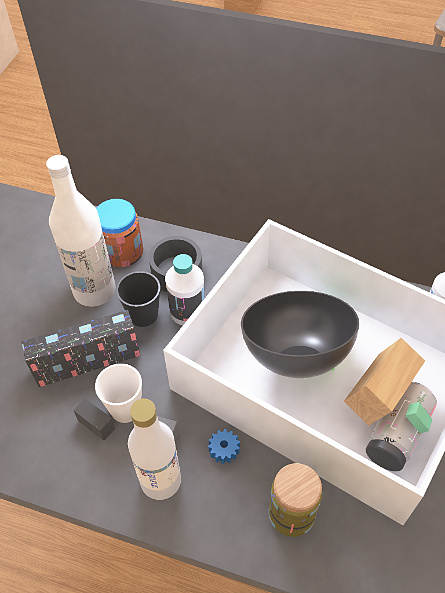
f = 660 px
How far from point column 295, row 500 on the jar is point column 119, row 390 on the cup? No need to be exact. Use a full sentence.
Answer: Between point column 119, row 390 on the cup and point column 295, row 500 on the jar, the distance is 13 inches.
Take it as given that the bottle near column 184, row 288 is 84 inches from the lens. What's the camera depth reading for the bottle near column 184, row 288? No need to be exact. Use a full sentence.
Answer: The camera depth at the bottle near column 184, row 288 is 84 inches.
